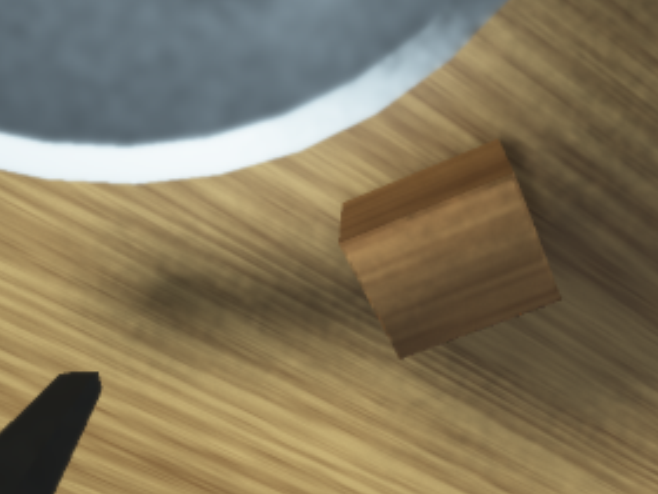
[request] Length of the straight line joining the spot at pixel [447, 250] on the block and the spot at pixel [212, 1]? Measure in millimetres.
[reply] approx 63 mm
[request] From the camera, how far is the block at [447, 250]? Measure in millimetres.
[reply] About 146 mm.
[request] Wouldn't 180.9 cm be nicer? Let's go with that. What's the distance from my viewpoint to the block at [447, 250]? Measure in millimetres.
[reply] Looks like 146 mm.
